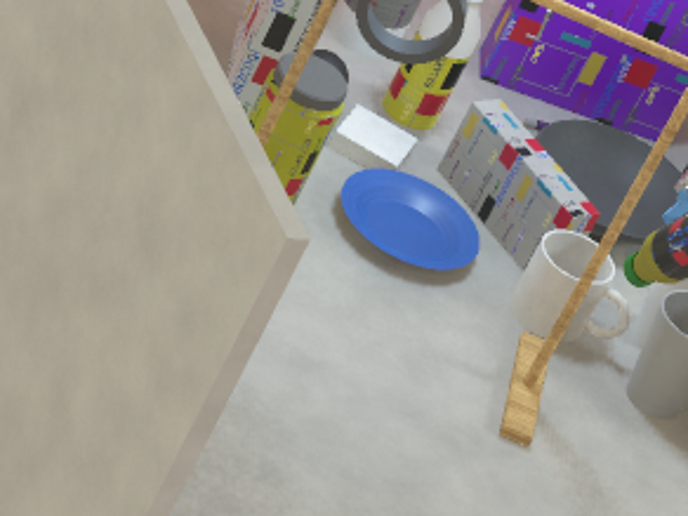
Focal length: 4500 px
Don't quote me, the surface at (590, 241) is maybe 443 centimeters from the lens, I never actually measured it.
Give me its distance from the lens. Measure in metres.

Approximately 4.31m

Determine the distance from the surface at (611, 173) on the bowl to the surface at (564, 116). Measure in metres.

Approximately 0.1m

